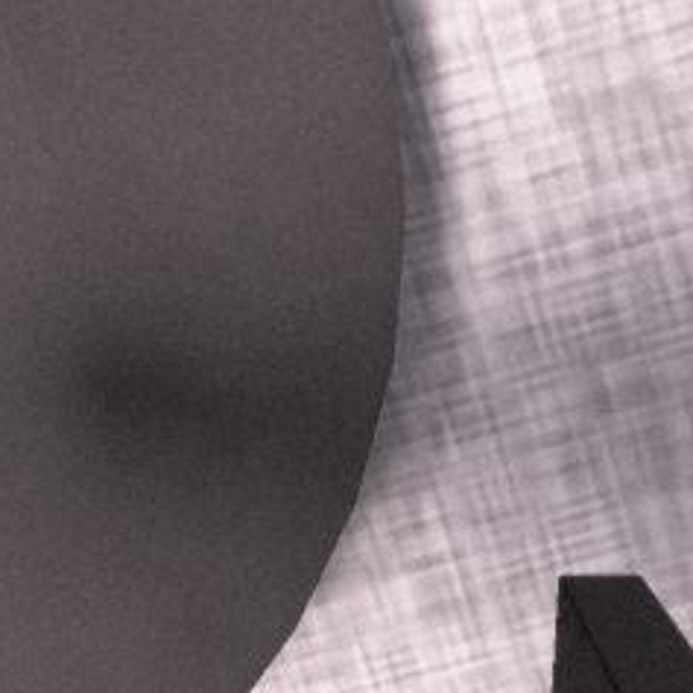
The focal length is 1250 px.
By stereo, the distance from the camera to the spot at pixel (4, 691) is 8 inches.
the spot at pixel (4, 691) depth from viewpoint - 8 inches
